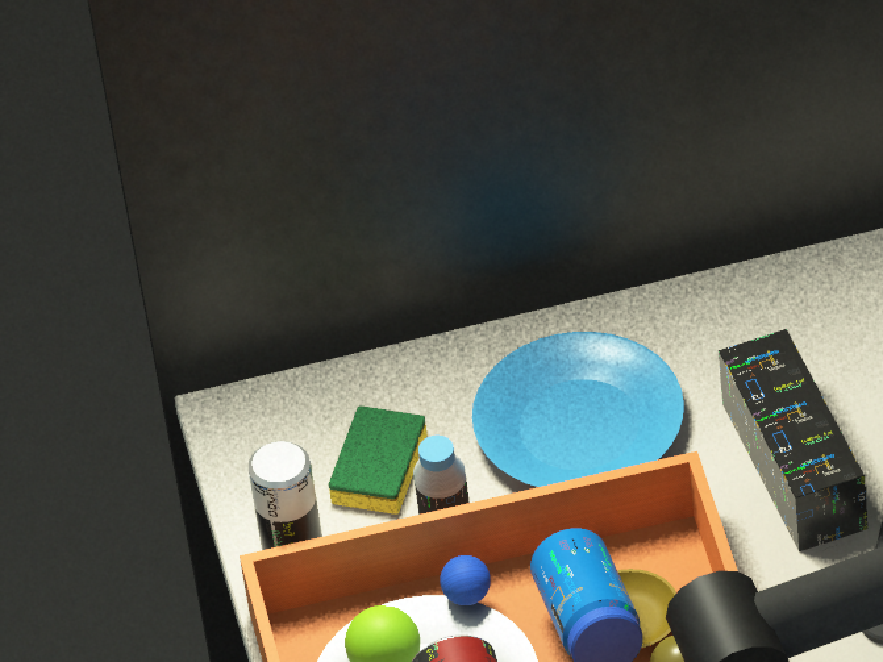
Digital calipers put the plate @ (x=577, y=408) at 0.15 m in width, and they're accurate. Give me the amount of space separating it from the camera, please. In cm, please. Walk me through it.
Physical size ≈ 15.0 cm (from the question)
Endpoints: (474, 427), (677, 381)
Apparent size = √((677 − 474)² + (427 − 381)²) = 208 px
Focal length ≈ 6320 px
Distance = focal length × physical size ÷ apparent size = 6320 × 15.0 ÷ 208 = 455.8 cm
